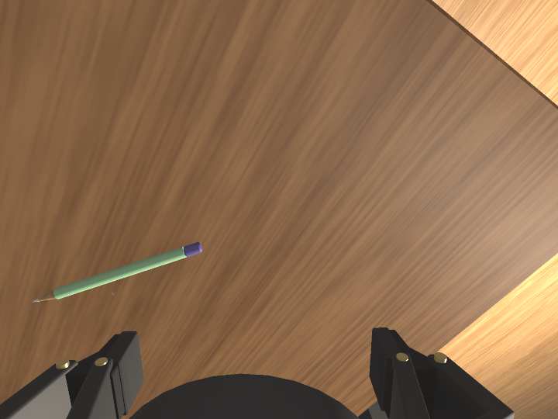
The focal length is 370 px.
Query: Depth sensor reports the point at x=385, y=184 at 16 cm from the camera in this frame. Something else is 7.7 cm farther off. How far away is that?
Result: 23.7 cm
